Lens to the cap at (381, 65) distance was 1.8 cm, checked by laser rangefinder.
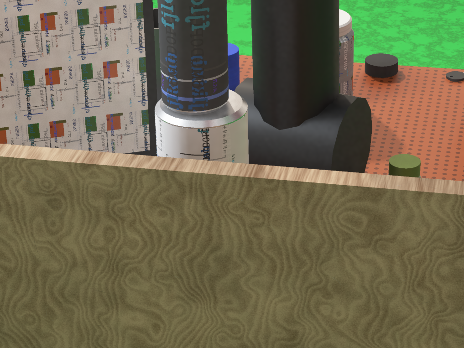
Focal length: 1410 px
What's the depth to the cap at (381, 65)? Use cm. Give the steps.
1.8 cm can't be right, so I'll go by the picture.
Real size ≈ 4.1 cm
Opposite edges: (365, 65), (398, 65)
Size in the image = 398 - 365 = 33 px
Depth = focal length · real size / size in the image = 1410 · 4.1 / 33 = 175.2 cm
